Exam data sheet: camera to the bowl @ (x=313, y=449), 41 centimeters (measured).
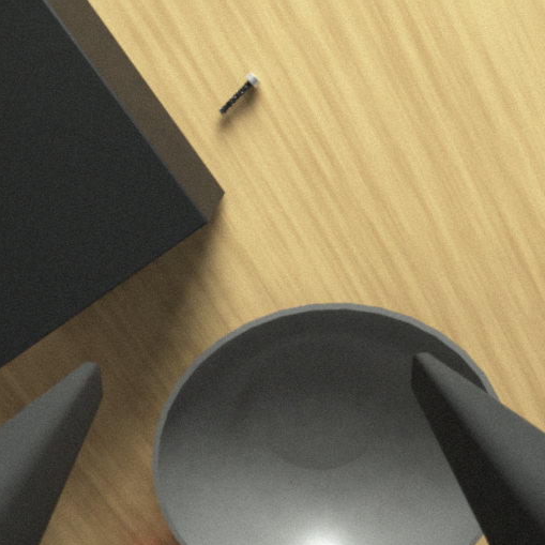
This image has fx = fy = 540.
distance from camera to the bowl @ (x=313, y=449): 41 centimeters
